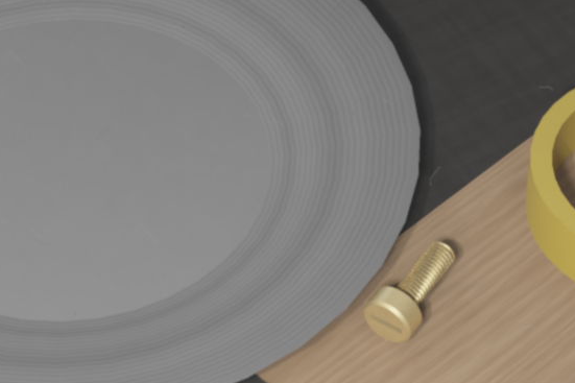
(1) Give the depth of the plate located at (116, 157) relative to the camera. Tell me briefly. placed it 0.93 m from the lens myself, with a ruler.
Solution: Depth: 0.93 m.
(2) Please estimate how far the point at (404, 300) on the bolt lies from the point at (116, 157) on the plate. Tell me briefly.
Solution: Straight line: 0.13 m.
